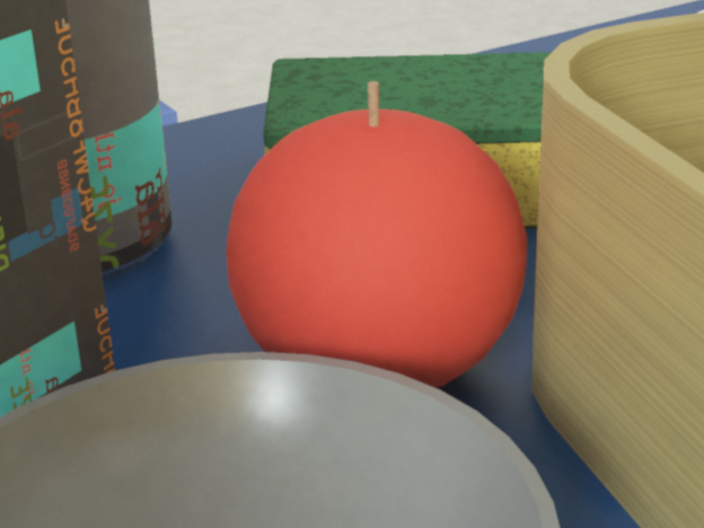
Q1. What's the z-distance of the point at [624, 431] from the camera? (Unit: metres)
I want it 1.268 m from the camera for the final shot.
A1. 0.267

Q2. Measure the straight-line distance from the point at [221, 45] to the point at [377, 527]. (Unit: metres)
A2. 3.008

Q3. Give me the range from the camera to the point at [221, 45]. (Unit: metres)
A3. 3.186

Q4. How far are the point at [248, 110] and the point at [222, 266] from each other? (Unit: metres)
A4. 0.129

